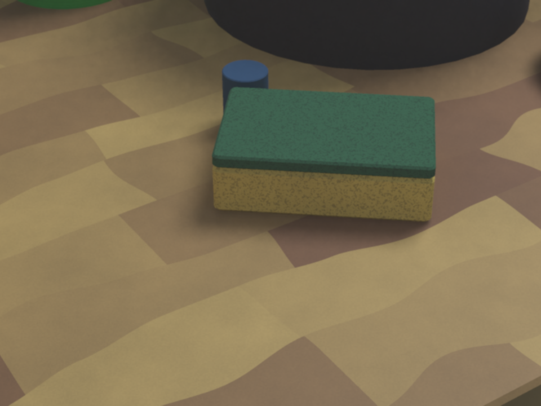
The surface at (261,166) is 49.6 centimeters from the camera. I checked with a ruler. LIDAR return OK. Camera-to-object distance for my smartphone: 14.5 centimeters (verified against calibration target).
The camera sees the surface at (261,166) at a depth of 49.6 centimeters.
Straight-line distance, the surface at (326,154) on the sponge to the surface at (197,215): 6.3 centimeters.
